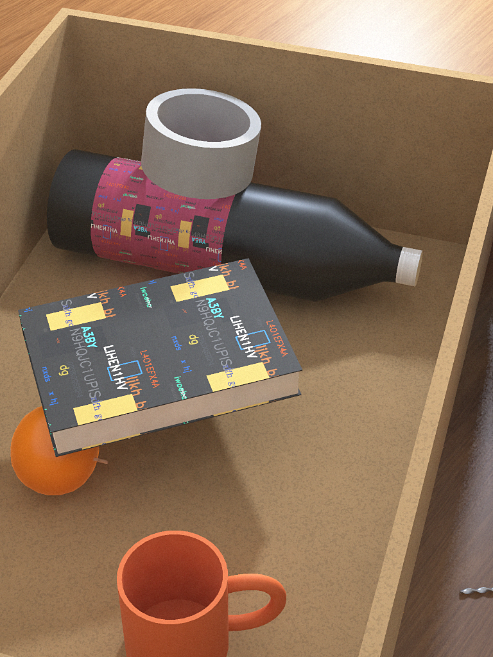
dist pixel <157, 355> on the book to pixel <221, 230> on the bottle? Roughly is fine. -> 7 inches
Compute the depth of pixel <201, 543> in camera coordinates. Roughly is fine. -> 28 inches
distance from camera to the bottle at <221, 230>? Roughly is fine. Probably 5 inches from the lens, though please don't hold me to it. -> 37 inches
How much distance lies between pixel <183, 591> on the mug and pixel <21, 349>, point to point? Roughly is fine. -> 11 inches
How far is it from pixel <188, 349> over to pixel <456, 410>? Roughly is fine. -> 9 inches
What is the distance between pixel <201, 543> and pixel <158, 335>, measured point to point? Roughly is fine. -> 7 inches
